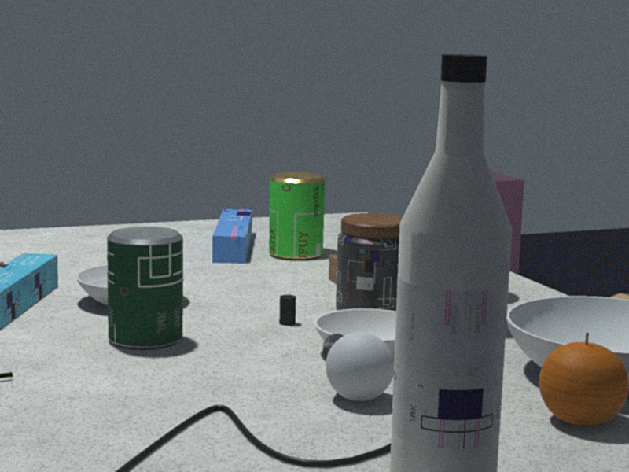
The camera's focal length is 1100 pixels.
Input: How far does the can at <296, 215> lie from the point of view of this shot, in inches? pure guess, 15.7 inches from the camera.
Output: Depth: 57.3 inches.
